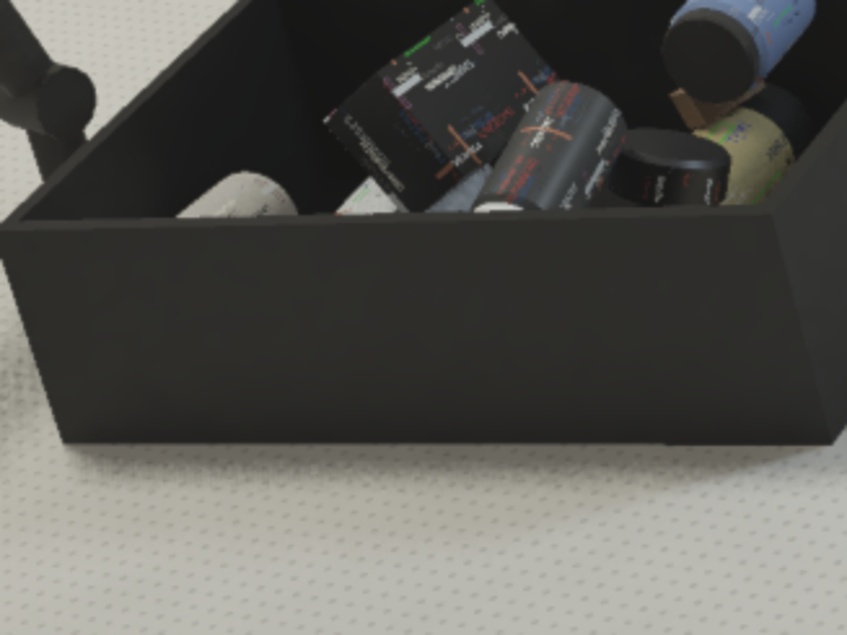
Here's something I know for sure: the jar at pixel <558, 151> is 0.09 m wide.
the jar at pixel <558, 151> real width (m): 0.09
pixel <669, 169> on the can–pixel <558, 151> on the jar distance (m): 0.13
